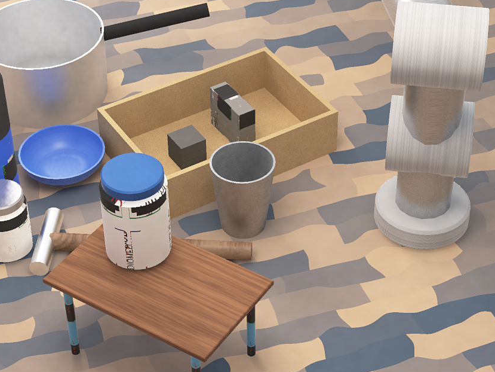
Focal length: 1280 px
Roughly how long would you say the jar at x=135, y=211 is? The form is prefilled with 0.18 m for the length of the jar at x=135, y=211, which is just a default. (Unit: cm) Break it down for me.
Depth ≈ 154.7 cm
Endpoints: (131, 153), (138, 269)
Span in pixels = √((138 − 131)² + (269 − 153)²) = 116 px
Physical span = depth × span in pixels / focal length = 154.7 × 116 / 1280 = 14.0 cm
